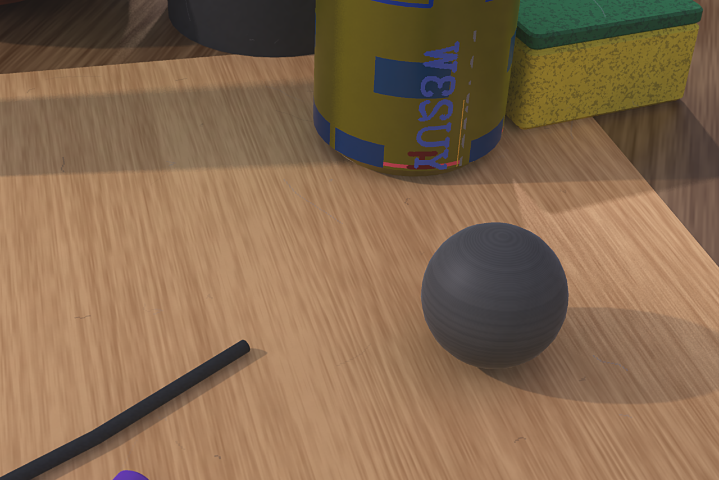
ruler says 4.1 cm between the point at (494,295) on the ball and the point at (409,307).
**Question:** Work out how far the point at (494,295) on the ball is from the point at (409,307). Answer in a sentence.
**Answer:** It comes to 4.1 cm.

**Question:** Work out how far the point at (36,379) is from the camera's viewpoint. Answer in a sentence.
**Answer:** That's 26 cm.

